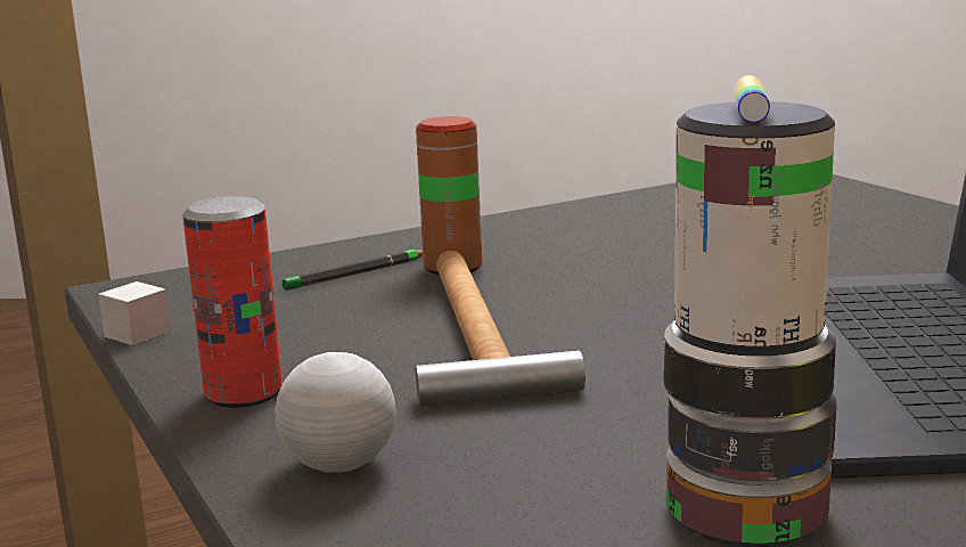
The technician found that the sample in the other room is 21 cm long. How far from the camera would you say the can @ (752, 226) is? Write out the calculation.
Physical span ≈ 10.9 cm
Edge pixels: (753, 351), (755, 123)
Span in pixels = √((755 - 753)² + (351 - 123)²) = 228 px
Focal length ≈ 1190 px
Distance = focal length · physical span / span in pixels = 1190 · 10.9 / 228 = 56.9 cm
